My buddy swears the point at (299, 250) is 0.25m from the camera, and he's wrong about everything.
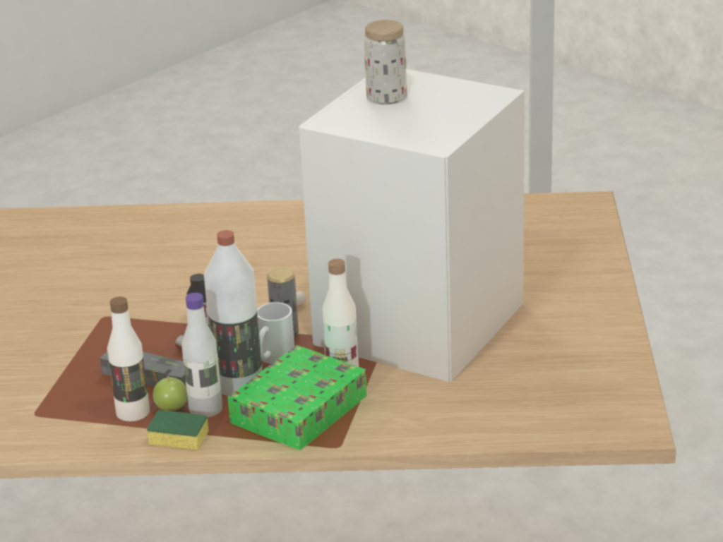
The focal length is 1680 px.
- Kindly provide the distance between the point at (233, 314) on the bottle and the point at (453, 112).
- Approximately 0.53m.
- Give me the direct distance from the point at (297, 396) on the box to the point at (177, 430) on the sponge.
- Approximately 0.22m.
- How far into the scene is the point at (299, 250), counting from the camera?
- Approximately 3.51m.
